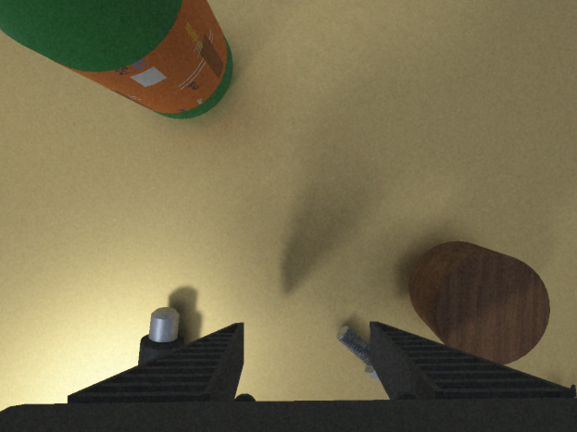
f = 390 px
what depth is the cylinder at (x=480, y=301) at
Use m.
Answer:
I'd say 0.145 metres.
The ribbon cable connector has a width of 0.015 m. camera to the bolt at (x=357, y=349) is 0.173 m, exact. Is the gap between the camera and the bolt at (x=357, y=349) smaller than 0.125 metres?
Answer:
no
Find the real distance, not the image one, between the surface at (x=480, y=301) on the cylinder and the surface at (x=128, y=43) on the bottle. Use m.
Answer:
Straight line: 0.143 metres.
